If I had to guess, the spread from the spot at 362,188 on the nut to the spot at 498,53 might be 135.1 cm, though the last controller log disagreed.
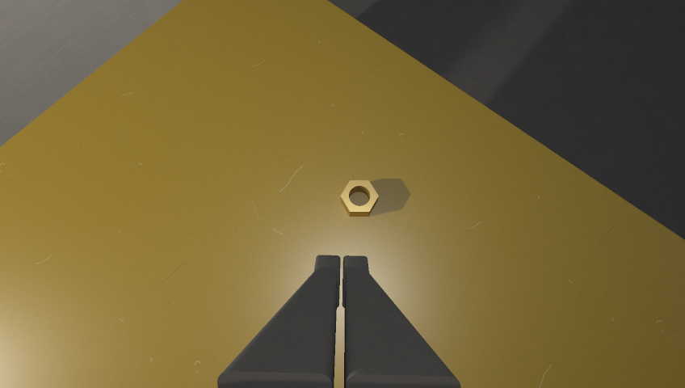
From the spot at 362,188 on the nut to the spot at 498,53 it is 99 cm.
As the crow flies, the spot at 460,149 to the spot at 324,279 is 34 cm.
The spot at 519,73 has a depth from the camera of 118.4 cm.
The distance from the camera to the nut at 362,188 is 41.2 cm.
